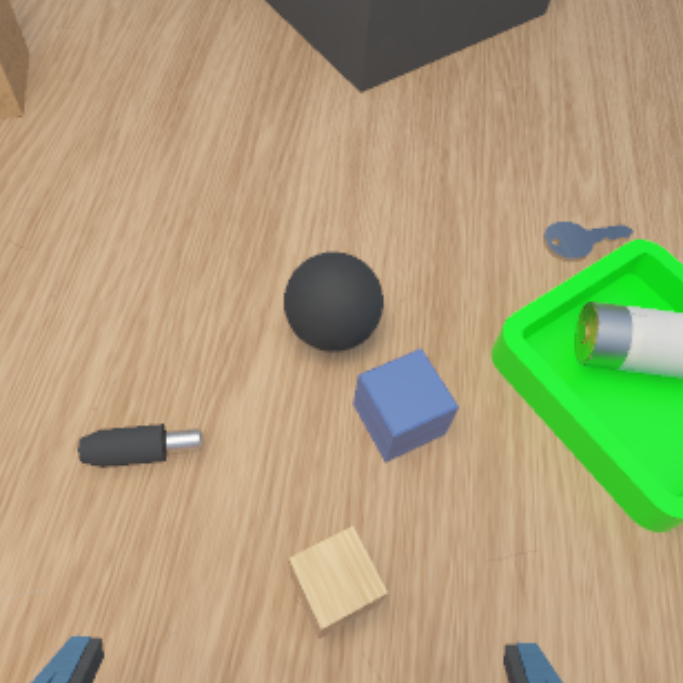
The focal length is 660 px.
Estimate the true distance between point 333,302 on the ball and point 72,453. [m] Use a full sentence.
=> Measured in 3D, the distance from point 333,302 on the ball to point 72,453 is 0.112 m.
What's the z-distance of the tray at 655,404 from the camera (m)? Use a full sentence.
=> Seen from the camera, the tray at 655,404 lies at a depth of 0.269 m.
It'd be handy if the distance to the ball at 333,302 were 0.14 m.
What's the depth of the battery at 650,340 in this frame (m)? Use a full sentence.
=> The camera is separated from the battery at 650,340 by 0.255 m.
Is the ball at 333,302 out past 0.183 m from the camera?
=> Yes
